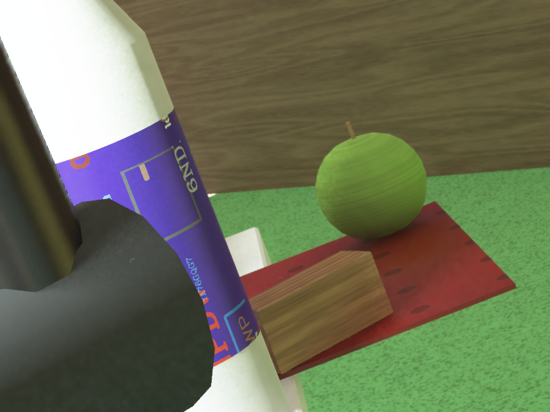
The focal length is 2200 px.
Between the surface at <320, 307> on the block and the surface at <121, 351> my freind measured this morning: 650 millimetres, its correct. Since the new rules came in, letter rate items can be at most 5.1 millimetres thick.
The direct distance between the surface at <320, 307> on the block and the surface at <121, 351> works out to 650 millimetres.
